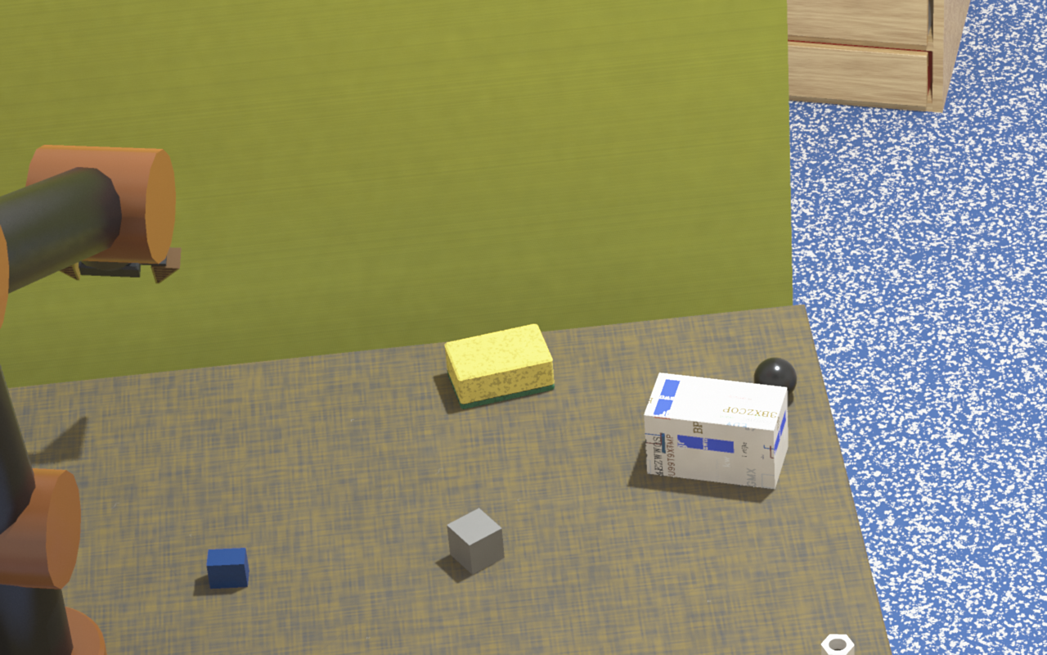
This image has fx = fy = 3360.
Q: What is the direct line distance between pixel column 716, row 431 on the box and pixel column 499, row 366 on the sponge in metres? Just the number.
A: 0.26
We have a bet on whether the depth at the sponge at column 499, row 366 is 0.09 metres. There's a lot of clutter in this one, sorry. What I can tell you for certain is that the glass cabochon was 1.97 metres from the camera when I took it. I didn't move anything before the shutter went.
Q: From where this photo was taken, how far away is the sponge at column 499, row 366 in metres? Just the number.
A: 3.33
